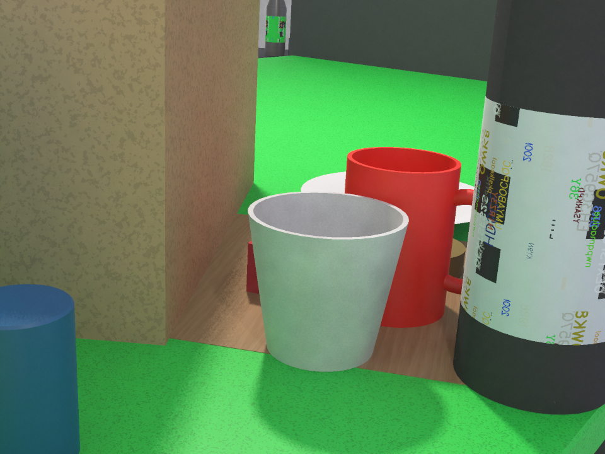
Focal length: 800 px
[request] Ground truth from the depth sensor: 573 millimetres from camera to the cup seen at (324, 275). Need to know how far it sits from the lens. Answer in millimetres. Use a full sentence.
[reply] The z-distance from the camera to the cup seen at (324, 275) is 573 millimetres.
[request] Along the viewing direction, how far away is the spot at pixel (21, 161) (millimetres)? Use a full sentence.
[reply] The range from the camera to the spot at pixel (21, 161) is 604 millimetres.
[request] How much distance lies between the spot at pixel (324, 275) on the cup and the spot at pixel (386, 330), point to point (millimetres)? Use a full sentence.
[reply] Going straight from the spot at pixel (324, 275) on the cup to the spot at pixel (386, 330) covers 141 millimetres.
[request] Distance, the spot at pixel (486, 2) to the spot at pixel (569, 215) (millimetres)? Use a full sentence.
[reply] A straight line from the spot at pixel (486, 2) to the spot at pixel (569, 215) would be 1975 millimetres long.
